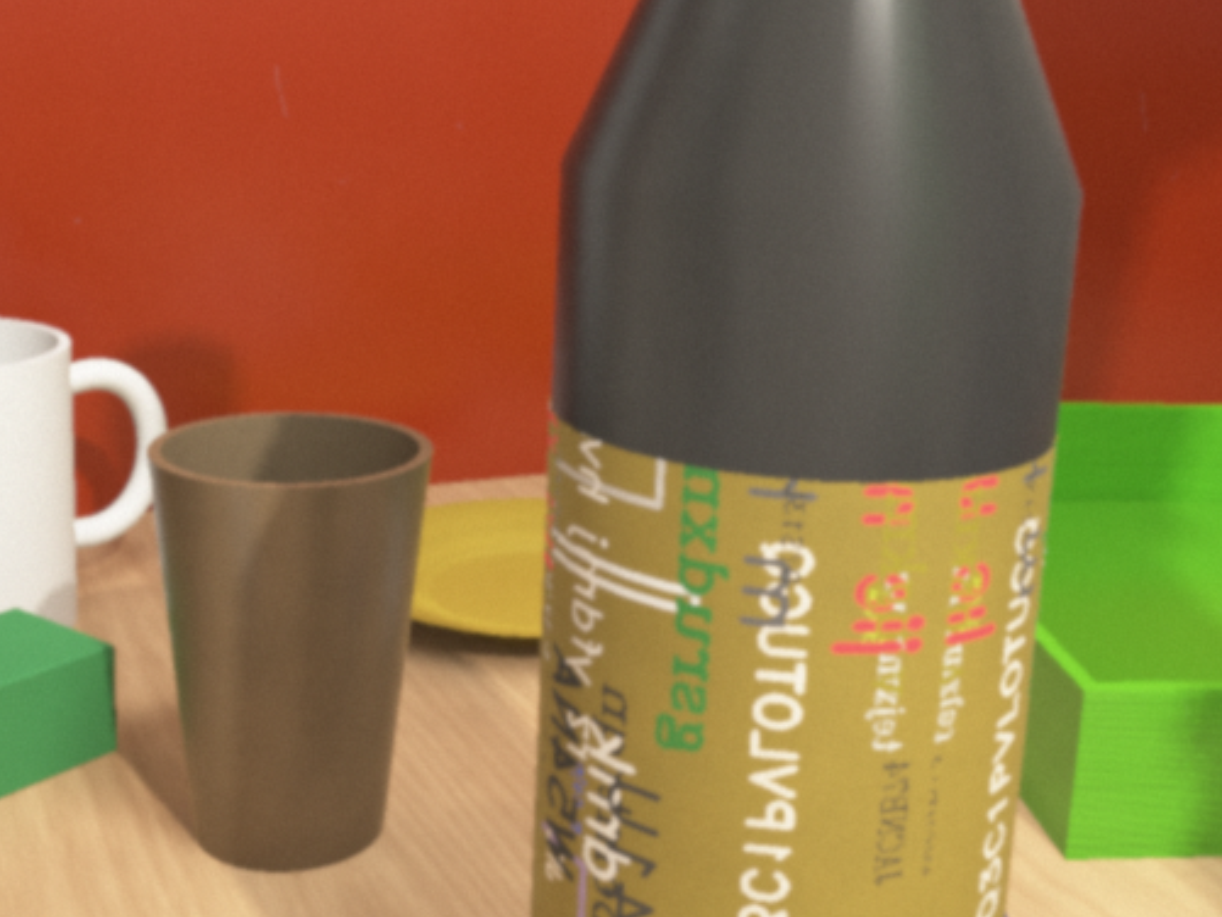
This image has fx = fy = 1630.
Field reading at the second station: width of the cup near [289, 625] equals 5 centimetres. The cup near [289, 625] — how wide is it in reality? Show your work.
Physical span = 5.0 cm (your figure)
So the width is 5.0 cm.
